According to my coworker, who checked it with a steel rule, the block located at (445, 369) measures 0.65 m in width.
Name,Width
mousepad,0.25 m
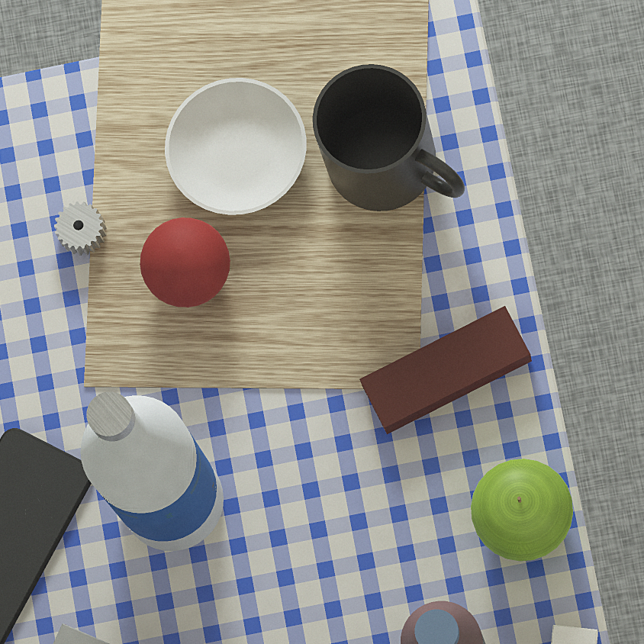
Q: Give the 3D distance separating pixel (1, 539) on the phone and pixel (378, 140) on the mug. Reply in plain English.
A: About 0.41 m.
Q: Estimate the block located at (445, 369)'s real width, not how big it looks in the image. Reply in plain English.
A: I think there's been a mix-up: it looks like 0.04 m, not 0.65 m.
